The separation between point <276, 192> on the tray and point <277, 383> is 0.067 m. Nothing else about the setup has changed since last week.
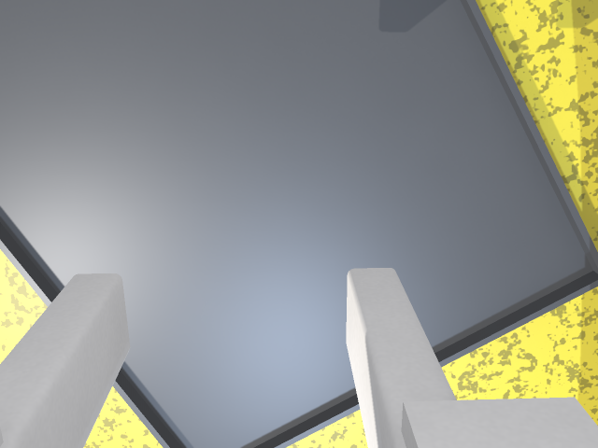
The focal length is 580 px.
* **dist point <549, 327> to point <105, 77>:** 0.162 m
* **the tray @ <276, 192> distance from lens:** 0.178 m
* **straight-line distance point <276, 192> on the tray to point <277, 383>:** 0.067 m
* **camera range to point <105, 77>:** 0.167 m
